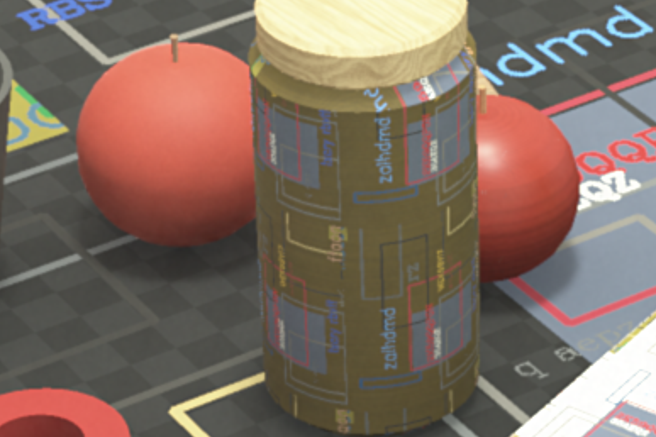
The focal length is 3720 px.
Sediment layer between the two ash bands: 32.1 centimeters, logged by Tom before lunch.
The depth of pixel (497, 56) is 142.4 centimeters.
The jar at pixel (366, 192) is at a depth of 116.1 centimeters.
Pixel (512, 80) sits 140.9 centimeters from the camera.
